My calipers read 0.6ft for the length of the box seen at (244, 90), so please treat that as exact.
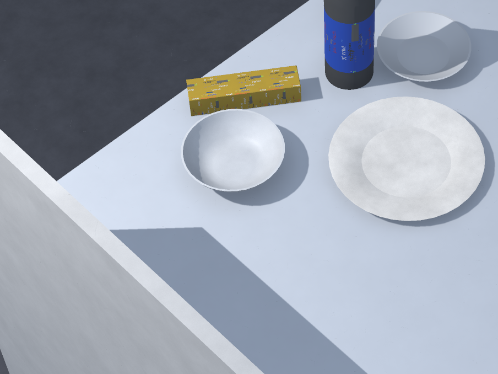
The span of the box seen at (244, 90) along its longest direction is 0.6ft.
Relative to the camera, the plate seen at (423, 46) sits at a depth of 8ft.
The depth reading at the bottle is 7.4ft.
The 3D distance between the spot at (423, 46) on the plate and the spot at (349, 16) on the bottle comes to 0.8ft.
